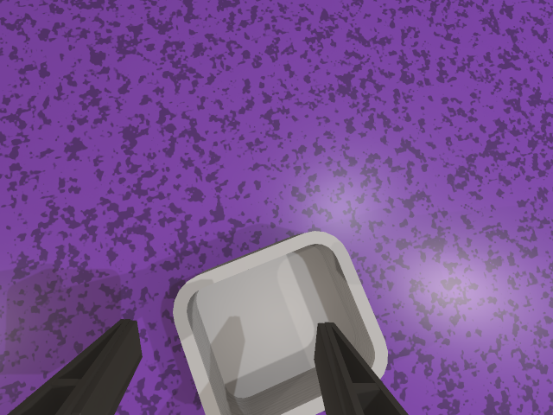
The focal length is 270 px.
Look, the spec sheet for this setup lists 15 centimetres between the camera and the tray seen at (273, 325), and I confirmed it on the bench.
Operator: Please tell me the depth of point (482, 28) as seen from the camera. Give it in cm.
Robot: about 20 centimetres
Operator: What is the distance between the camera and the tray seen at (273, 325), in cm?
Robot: 15 centimetres
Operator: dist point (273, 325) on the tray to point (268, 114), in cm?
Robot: about 12 centimetres
